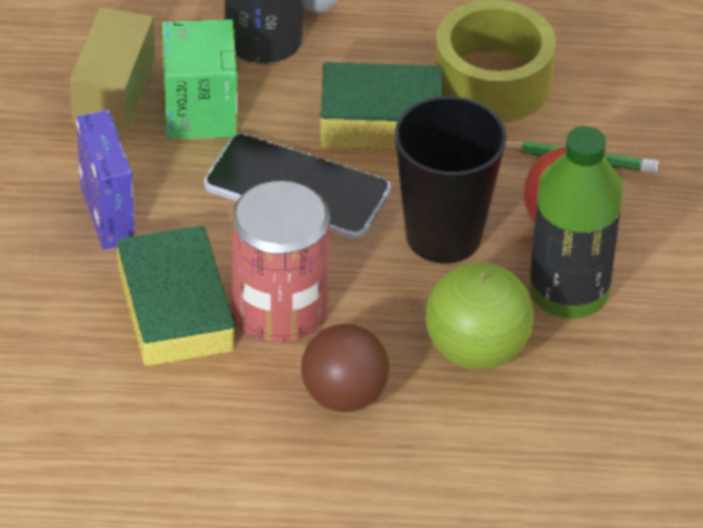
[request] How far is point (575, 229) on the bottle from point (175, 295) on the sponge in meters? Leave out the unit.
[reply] 0.3
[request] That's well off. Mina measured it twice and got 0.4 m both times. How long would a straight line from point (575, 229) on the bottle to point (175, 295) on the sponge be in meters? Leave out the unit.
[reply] 0.4
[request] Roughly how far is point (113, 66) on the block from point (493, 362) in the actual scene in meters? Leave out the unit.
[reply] 0.5
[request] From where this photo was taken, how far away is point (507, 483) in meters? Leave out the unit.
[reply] 2.8
